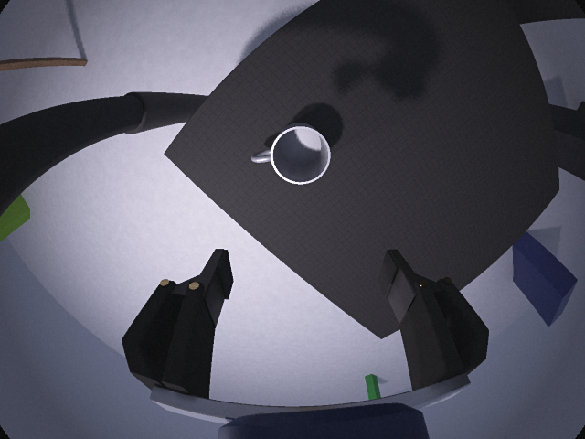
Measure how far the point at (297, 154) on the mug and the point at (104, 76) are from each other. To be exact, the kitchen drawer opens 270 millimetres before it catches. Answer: ~1494 millimetres
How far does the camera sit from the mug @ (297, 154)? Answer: ~393 millimetres
